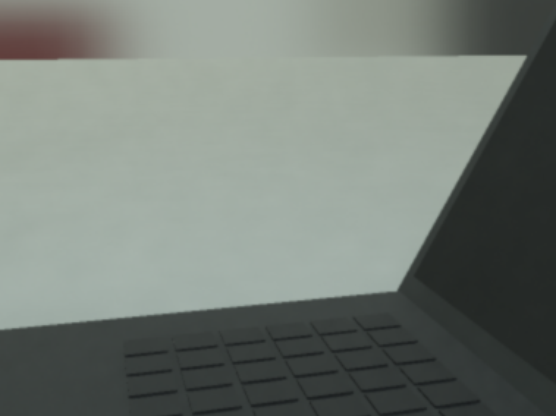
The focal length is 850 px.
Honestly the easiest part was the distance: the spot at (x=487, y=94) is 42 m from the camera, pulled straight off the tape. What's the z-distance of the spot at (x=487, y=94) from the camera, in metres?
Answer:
I think there's been a mix-up: it looks like 1.742 m, not 42 m.
